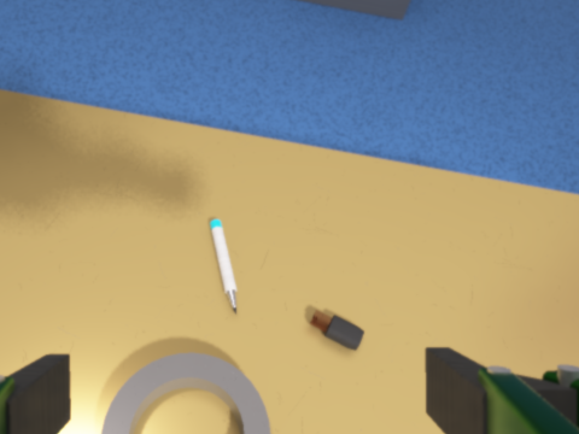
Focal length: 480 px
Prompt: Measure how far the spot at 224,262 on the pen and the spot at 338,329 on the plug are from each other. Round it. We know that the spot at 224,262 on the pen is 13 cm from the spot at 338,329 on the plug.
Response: It comes to 13 cm.

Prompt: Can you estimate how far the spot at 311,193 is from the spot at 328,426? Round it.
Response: I get 26 cm.

